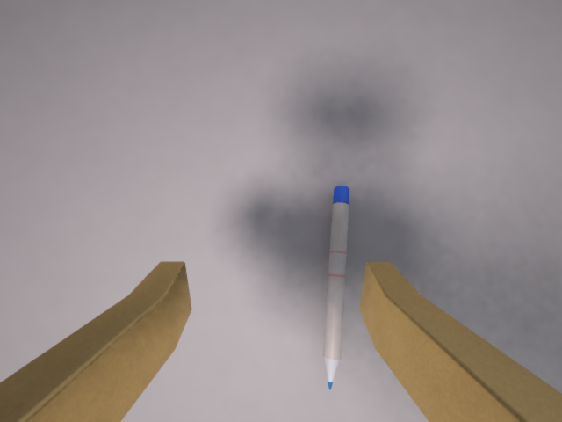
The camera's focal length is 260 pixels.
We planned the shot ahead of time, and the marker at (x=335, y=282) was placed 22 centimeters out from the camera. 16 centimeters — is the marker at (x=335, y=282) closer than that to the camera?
no
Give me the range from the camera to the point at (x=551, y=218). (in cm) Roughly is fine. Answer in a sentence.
The depth is 23 centimeters.
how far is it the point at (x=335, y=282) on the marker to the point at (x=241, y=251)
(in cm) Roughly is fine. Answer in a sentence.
It comes to 9 centimeters.
